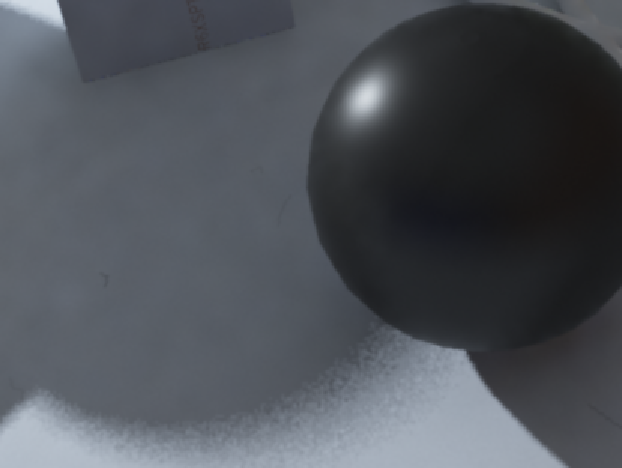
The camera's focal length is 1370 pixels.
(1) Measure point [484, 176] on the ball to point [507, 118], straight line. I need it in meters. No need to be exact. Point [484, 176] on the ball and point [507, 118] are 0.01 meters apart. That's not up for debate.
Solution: 0.01 meters
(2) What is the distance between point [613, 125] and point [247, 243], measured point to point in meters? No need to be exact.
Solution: about 0.09 meters
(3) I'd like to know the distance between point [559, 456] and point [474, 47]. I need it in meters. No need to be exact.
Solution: about 0.07 meters
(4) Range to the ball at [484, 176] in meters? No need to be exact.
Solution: about 0.22 meters
